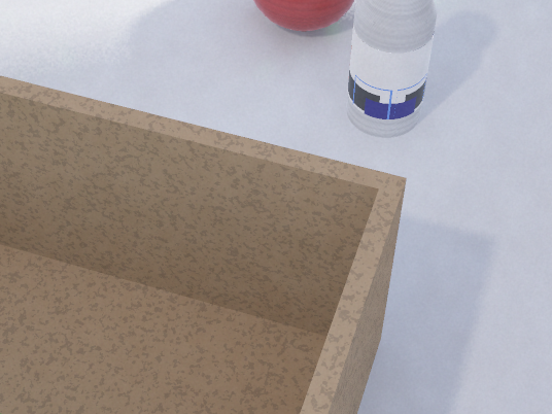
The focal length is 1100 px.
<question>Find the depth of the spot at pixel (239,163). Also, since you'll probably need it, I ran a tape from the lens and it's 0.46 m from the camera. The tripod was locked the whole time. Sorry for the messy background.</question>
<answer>0.46 m</answer>
